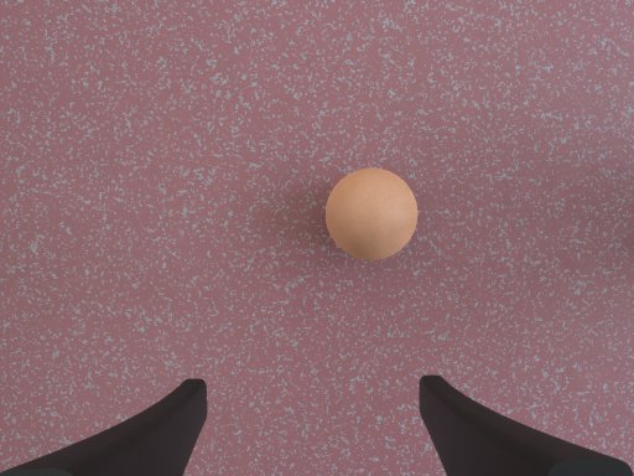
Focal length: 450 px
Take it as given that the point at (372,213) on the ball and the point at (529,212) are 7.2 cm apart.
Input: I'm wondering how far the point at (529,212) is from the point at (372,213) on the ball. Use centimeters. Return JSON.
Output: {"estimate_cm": 7.2}
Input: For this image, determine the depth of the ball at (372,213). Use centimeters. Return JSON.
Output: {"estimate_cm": 13.8}
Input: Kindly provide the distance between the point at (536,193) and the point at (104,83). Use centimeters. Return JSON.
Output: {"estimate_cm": 16.6}
